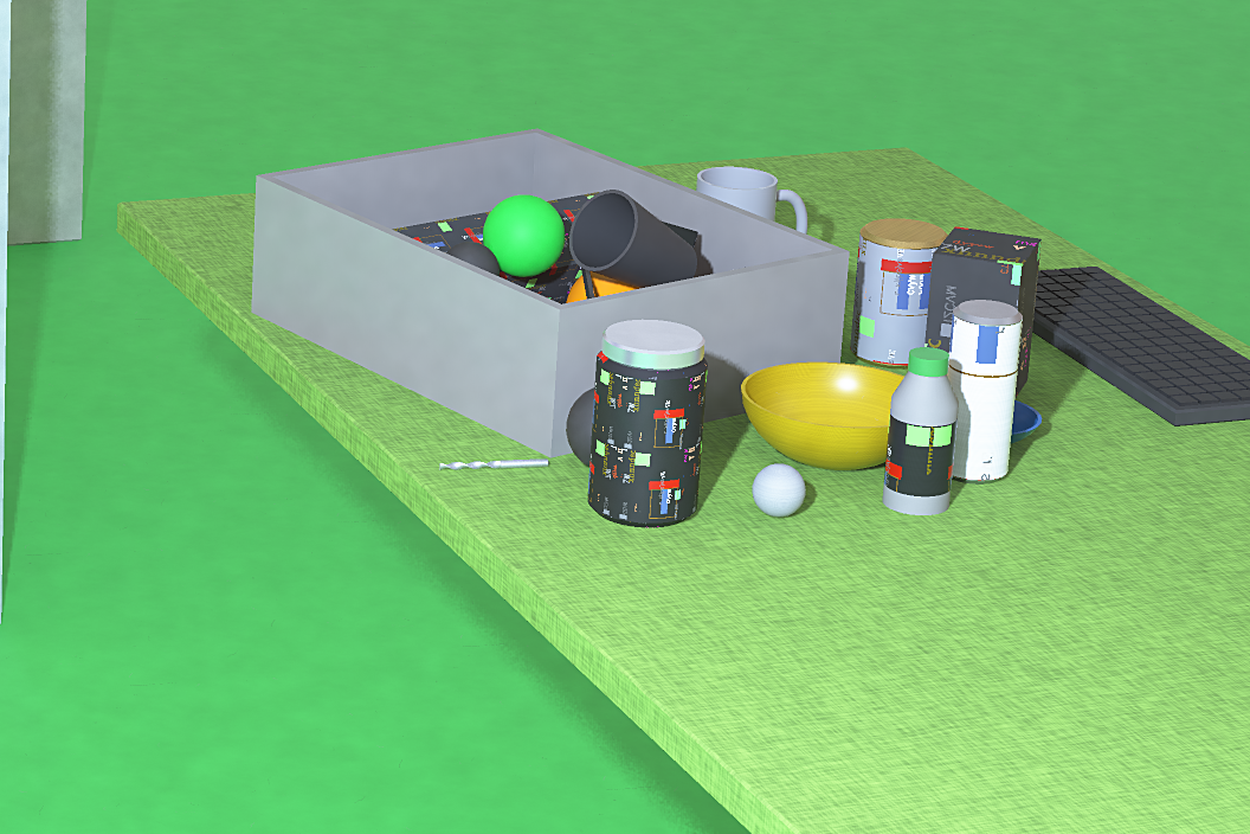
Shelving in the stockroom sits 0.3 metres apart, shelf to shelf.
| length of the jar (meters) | 0.15 |
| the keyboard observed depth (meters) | 3.43 |
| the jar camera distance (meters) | 3 |
